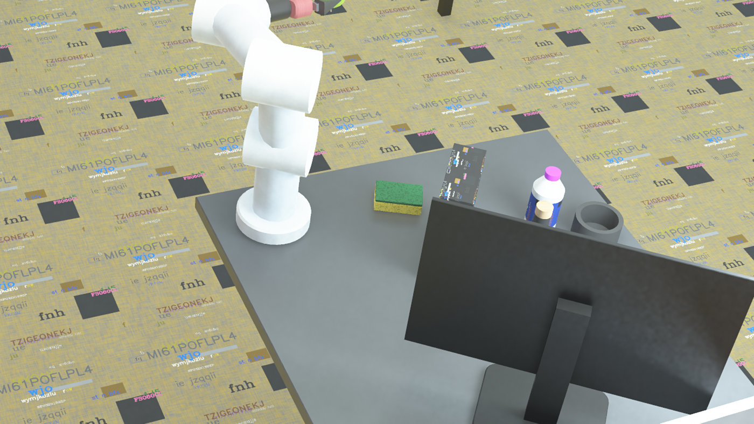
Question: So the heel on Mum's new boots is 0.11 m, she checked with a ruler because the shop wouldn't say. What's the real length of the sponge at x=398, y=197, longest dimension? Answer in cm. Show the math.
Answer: Distance ≈ 277.8 cm
Edges: (374, 194), (422, 200)
Size in pixels = √((422 − 374)² + (200 − 194)²) = 48 px
Focal length ≈ 1430 px
Actual size = distance × size in pixels ÷ focal length = 277.8 × 48 ÷ 1430 = 9.3 cm
